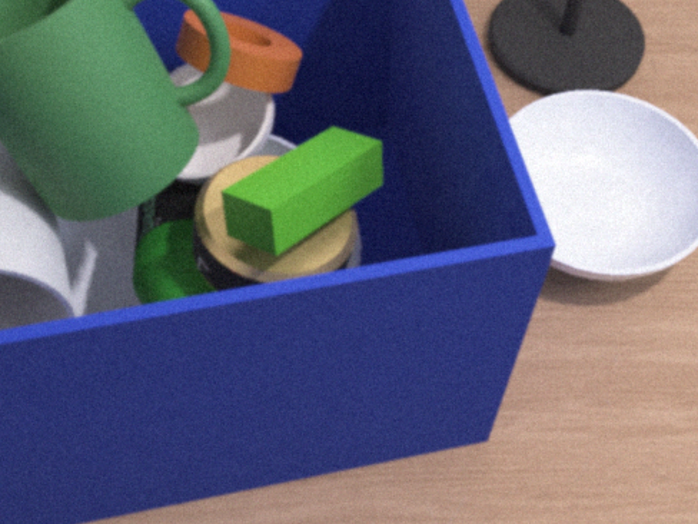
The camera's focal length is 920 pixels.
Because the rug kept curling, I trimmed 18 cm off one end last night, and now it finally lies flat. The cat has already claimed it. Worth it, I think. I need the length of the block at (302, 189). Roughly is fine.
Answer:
Approximately 9 cm.
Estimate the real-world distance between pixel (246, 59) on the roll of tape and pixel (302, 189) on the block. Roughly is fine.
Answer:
Approximately 9 cm.
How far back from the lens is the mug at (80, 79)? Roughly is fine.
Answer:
Approximately 40 cm.
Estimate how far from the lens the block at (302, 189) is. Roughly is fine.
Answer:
Approximately 43 cm.
